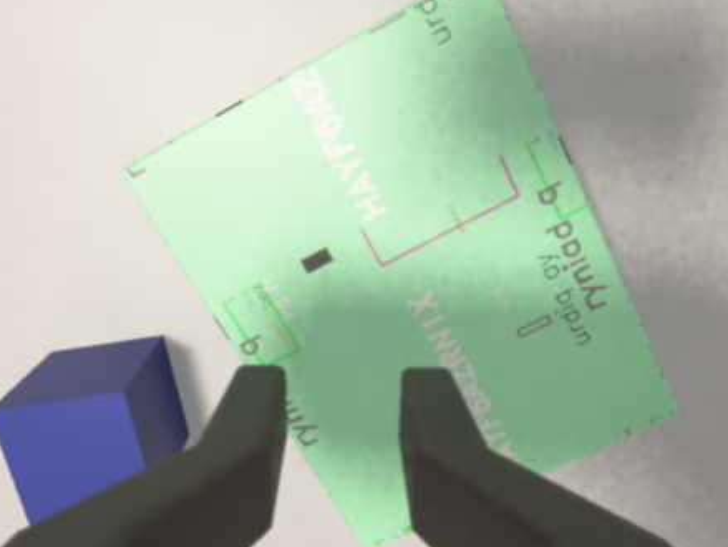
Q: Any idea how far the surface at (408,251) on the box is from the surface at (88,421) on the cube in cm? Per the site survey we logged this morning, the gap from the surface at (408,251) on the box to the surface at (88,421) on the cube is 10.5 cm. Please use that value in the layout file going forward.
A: 10.5 cm
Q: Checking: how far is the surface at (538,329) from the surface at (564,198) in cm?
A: 4 cm
